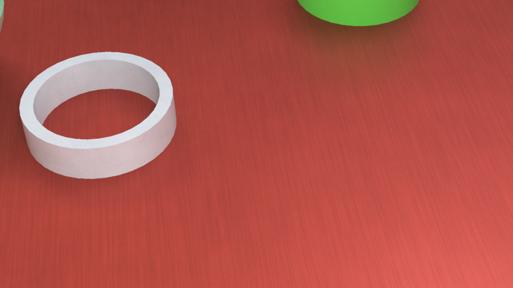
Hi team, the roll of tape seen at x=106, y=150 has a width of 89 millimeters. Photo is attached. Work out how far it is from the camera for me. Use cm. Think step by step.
True size ≈ 8.9 cm (your figure)
Opposite edges: (24, 130), (173, 100)
Size in the image = √((173 - 24)² + (130 - 100)²) = 152 px
Focal length ≈ 1010 px
Distance from the camera = focal length × true size / size in the image = 1010 × 8.9 / 152 = 59.1 cm
